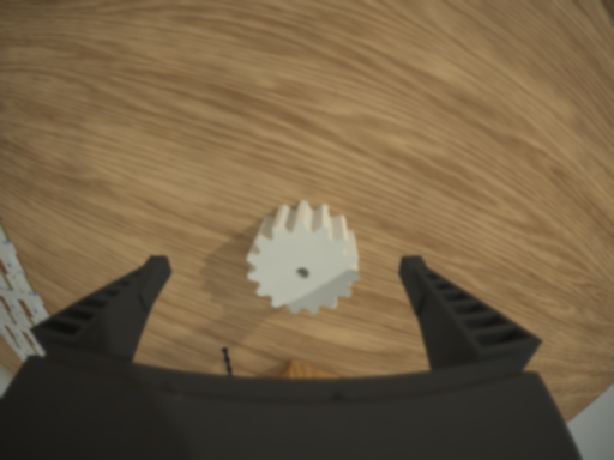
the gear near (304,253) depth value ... 12.3 cm.
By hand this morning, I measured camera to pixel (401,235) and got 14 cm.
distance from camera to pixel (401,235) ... 14 cm.
